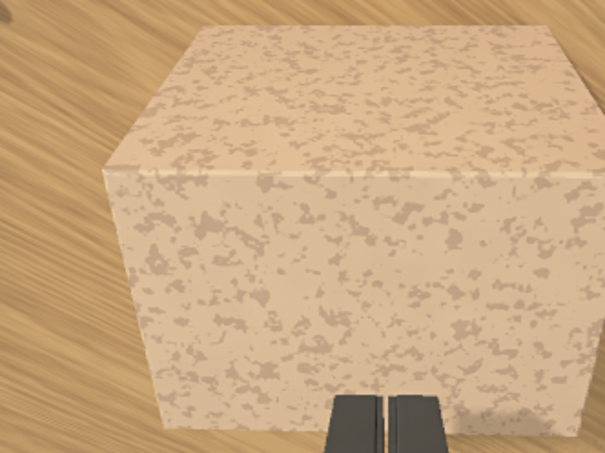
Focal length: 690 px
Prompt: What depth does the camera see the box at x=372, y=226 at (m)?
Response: 0.141

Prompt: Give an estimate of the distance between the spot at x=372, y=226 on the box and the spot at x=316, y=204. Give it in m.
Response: 0.013

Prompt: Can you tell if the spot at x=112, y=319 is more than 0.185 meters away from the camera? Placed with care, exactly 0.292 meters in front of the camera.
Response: yes

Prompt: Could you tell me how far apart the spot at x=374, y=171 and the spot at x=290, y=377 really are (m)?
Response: 0.06

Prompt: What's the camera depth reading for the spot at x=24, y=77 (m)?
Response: 0.234

